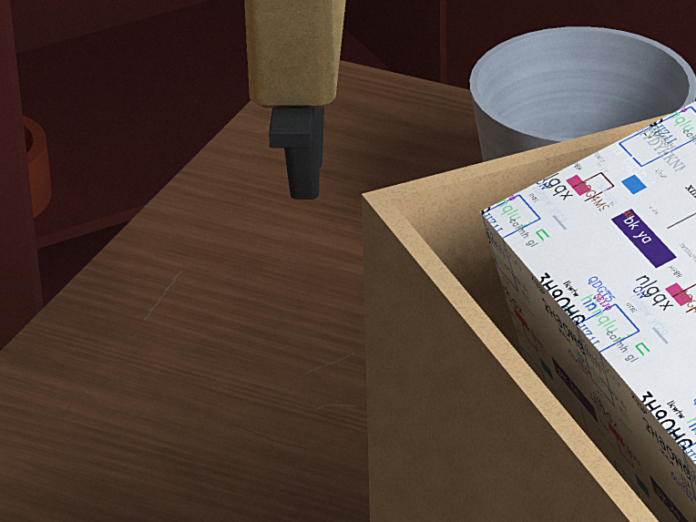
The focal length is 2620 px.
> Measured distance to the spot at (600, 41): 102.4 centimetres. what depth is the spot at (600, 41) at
102.4 centimetres.
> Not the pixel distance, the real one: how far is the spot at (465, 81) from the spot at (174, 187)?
About 98 centimetres.
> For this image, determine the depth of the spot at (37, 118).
About 209.6 centimetres.
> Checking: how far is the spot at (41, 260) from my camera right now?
About 230.3 centimetres.
